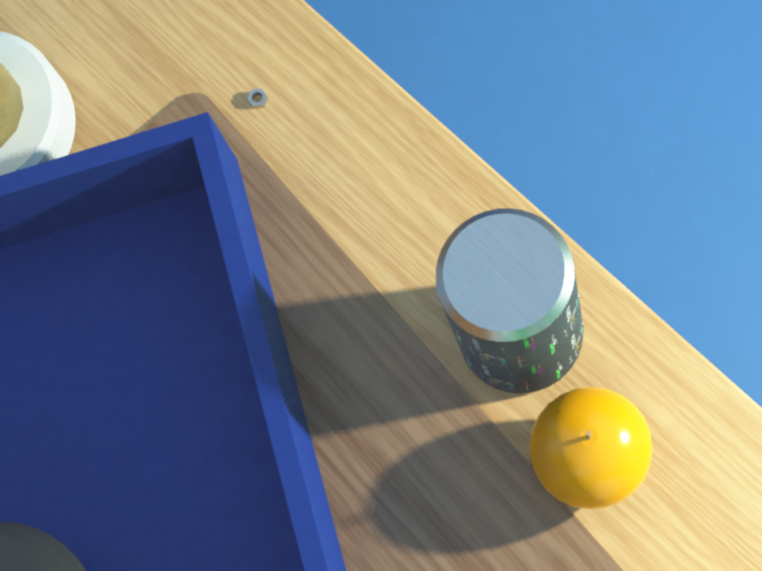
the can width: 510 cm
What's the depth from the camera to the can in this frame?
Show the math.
510 cm can't be right, so I'll go by the picture.
Real span ≈ 6.2 cm
Opposite edges: (446, 314), (576, 288)
Span in the image = √((576 − 446)² + (314 − 288)²) = 133 px
Focal length ≈ 1980 px
Depth = focal length × real span / span in the image = 1980 × 6.2 / 133 = 92.3 cm
